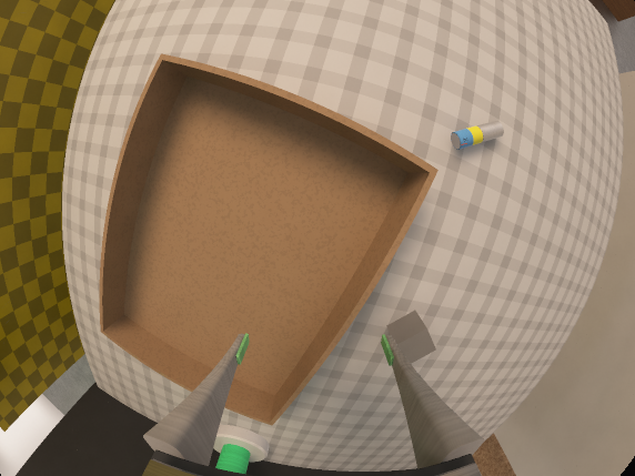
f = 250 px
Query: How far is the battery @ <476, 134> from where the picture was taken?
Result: In camera coordinates, the battery @ <476, 134> has a depth of 15.1cm.
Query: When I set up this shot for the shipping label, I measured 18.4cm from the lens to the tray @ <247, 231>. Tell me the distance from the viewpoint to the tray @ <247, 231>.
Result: The tray @ <247, 231> sits 18.4cm from the camera.
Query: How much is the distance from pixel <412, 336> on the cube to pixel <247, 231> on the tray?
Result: The direct distance between pixel <412, 336> on the cube and pixel <247, 231> on the tray works out to 15.5cm.
